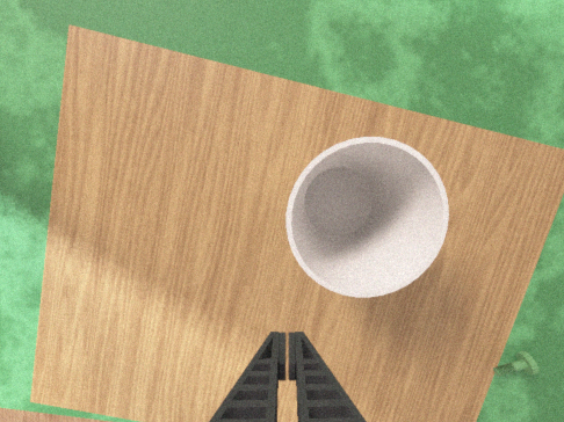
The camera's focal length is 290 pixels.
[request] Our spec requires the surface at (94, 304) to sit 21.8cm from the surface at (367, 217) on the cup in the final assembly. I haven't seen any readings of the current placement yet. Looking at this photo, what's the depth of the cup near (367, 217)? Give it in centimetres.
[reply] 24.8 centimetres
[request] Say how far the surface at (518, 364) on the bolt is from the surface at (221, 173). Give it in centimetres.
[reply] 31.7 centimetres
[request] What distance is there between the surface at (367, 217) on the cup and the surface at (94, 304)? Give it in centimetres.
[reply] 25.3 centimetres
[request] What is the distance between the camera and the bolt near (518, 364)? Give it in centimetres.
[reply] 26.1 centimetres
